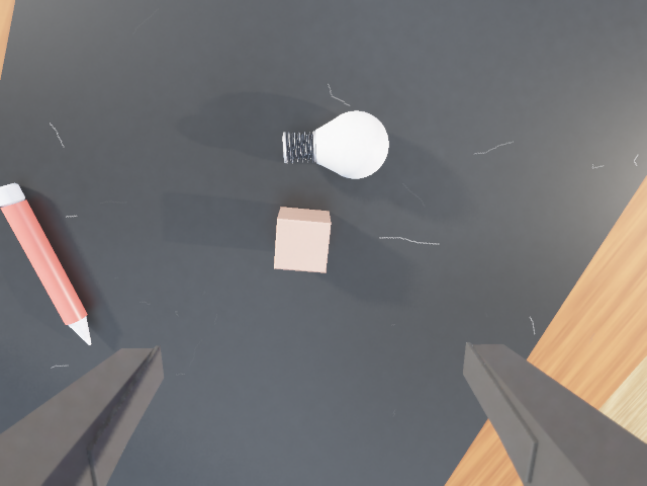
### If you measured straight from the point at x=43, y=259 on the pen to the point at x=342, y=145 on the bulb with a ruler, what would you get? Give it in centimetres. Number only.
15.2

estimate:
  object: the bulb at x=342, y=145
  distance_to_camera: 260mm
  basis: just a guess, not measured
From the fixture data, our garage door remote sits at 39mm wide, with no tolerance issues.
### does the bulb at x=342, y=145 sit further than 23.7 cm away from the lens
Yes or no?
No.

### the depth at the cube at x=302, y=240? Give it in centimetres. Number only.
19.1

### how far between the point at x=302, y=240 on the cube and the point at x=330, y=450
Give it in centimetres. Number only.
14.2

